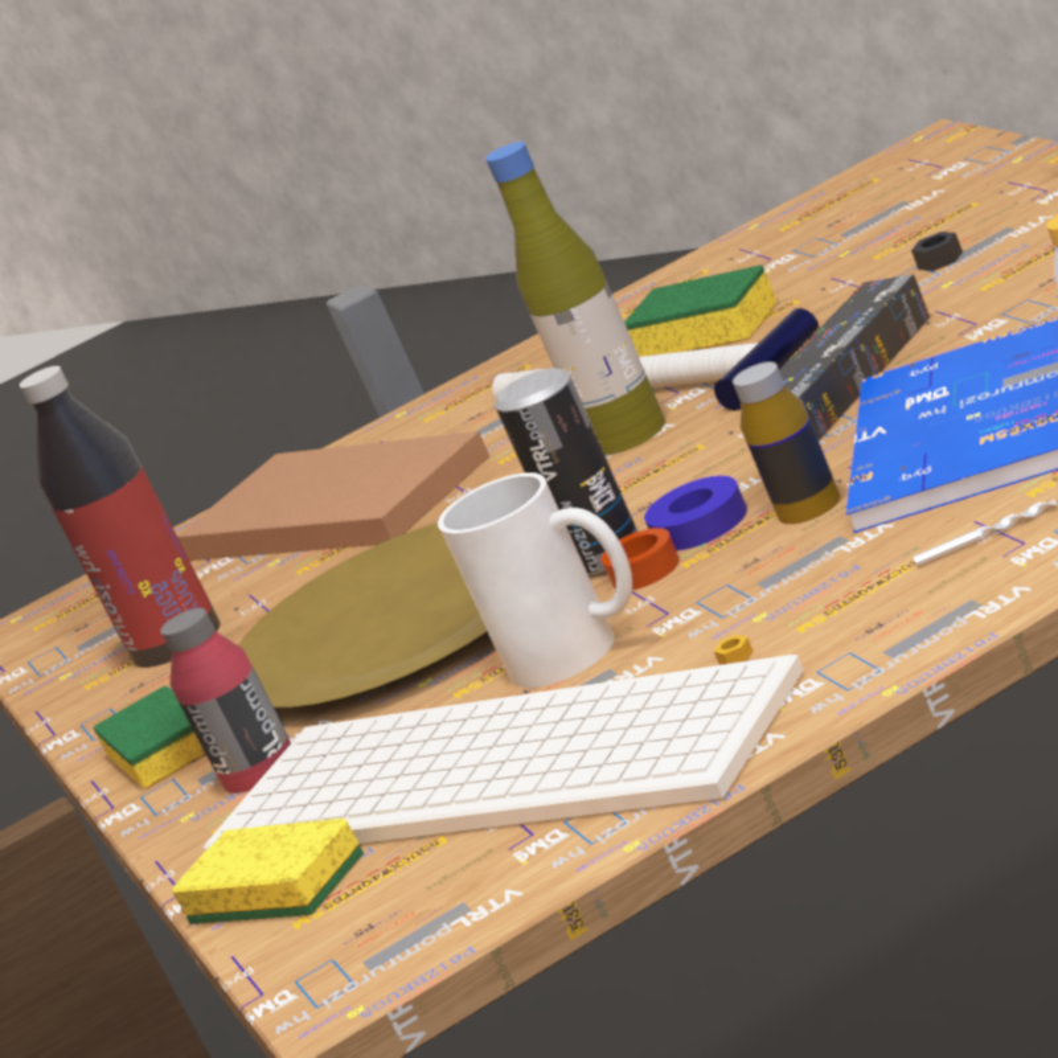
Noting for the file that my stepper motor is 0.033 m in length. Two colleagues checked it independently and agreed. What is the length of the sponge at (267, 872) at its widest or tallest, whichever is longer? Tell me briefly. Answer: 0.1 m end to end.
